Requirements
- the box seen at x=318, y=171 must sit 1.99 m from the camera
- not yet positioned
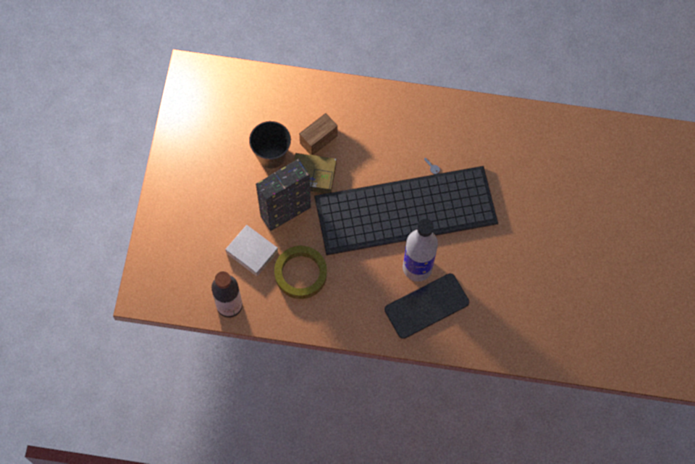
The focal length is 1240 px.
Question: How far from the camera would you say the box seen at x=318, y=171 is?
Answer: 2.54 m

